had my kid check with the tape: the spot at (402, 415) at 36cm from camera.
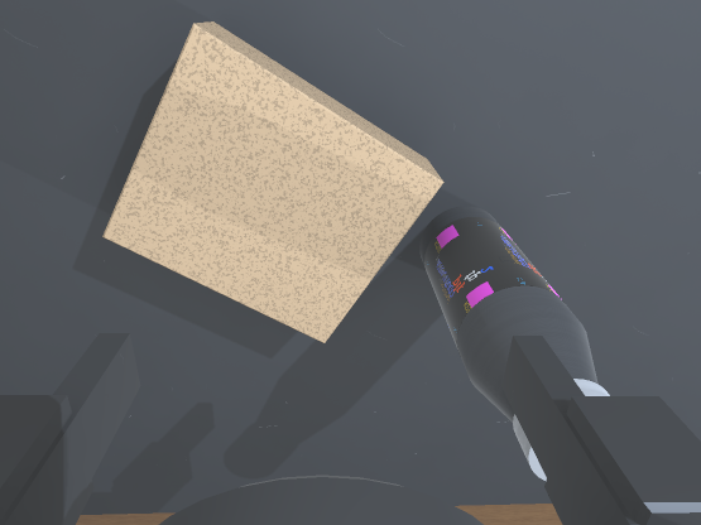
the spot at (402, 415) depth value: 36cm
